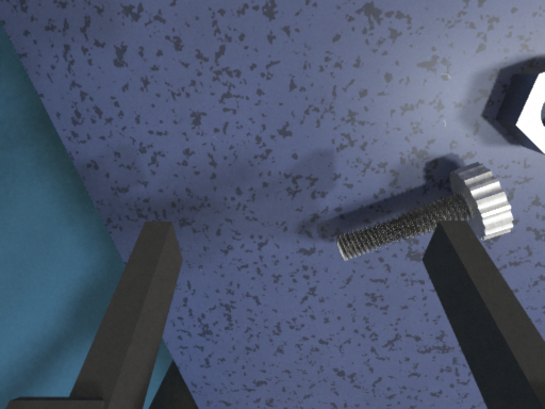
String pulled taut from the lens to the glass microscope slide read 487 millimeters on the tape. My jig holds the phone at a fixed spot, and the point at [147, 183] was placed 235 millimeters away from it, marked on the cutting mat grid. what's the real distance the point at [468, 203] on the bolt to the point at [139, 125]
about 207 millimeters
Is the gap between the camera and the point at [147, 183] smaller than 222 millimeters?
no
